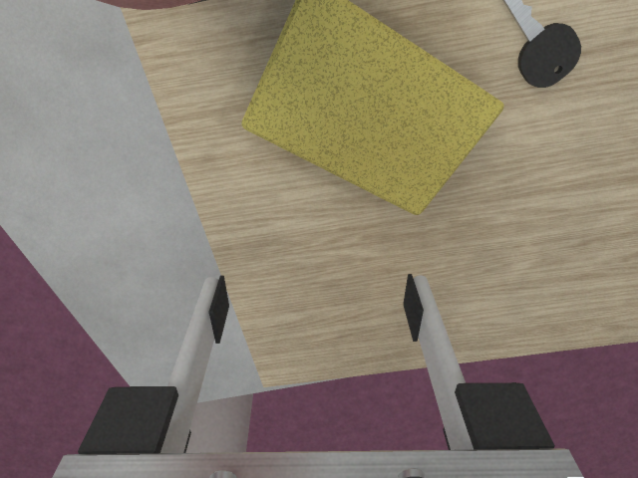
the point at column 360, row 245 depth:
26.1cm
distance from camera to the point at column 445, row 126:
18.1cm
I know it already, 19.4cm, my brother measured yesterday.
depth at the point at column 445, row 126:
19.4cm
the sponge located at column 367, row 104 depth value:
18.7cm
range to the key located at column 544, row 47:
20.8cm
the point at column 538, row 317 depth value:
32.5cm
